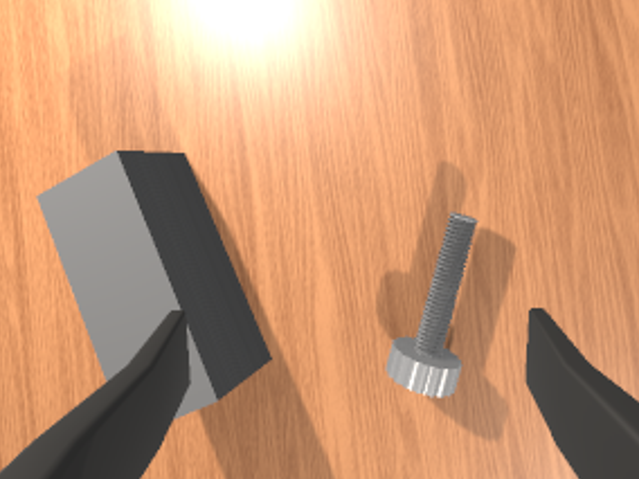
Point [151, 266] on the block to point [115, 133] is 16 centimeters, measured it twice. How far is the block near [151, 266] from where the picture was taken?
40.9 centimeters

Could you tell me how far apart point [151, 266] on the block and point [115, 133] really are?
16 centimeters

